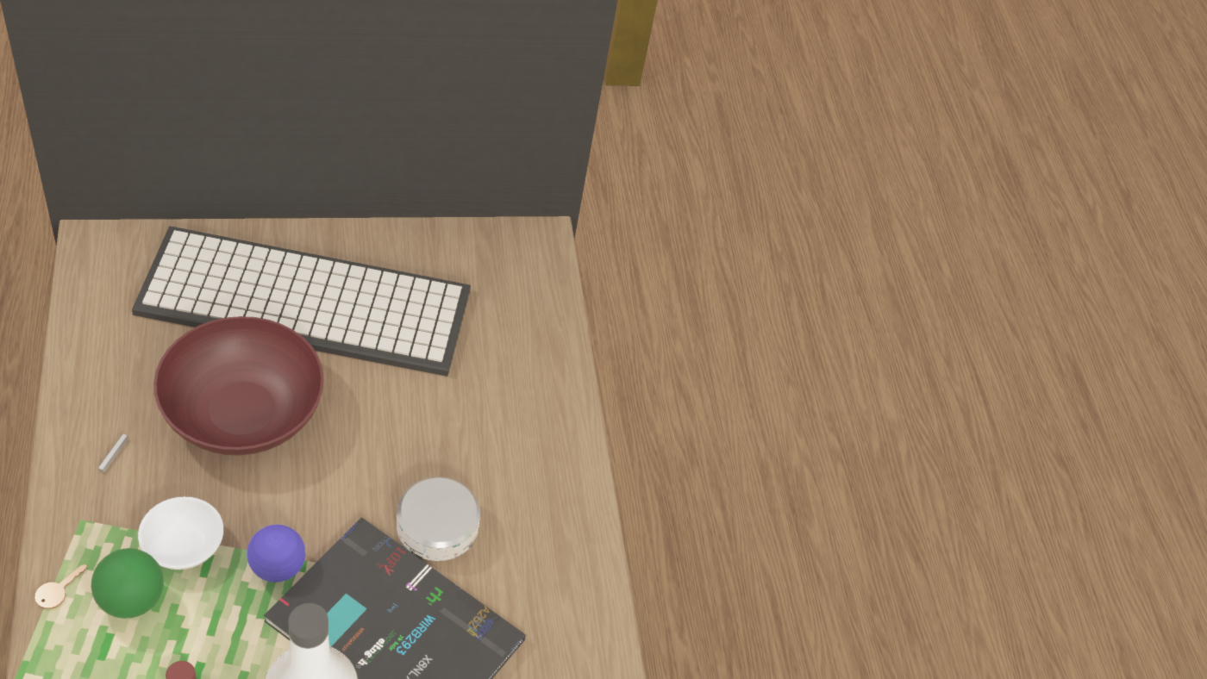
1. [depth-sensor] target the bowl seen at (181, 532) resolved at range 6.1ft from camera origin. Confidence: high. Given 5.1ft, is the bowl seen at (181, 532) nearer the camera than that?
No
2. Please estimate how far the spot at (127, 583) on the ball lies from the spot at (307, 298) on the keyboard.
1.7ft
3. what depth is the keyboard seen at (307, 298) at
6.9ft
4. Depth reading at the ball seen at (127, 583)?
5.7ft
